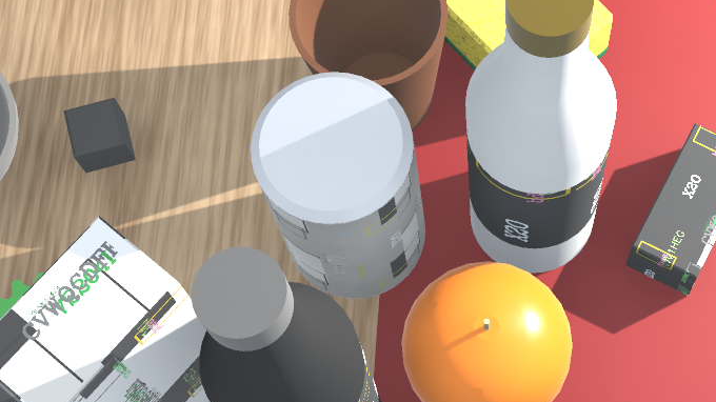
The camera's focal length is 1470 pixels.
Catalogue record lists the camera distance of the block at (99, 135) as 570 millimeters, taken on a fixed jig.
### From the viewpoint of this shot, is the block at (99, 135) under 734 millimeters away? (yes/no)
Yes.

